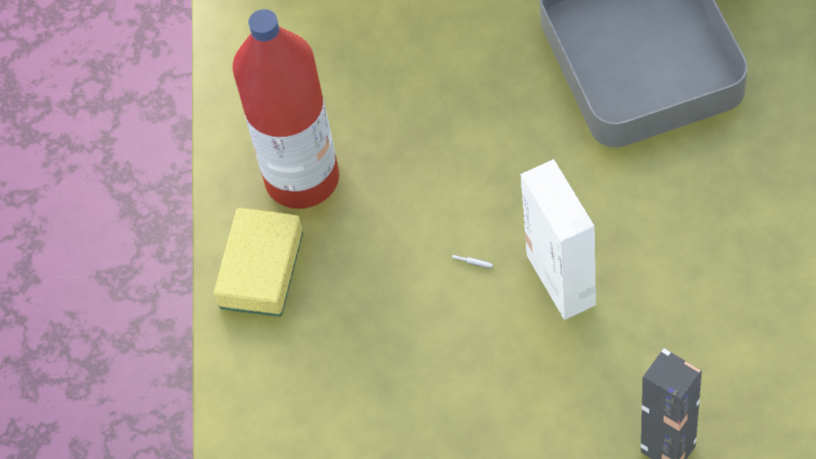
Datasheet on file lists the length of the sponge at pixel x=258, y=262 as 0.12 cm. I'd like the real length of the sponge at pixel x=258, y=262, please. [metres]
It looks closer to 0.12 m, so I'd double-check that 0.12 cm.
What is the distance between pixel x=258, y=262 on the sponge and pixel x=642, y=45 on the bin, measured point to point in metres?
~0.54 m
